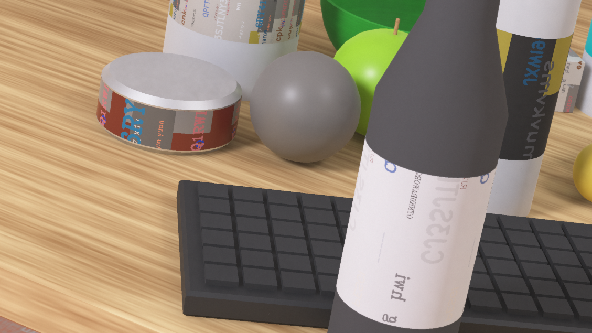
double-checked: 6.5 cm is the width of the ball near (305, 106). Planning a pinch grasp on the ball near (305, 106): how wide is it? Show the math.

Real span = 6.5 cm (as stated)
So the width is 6.5 cm.
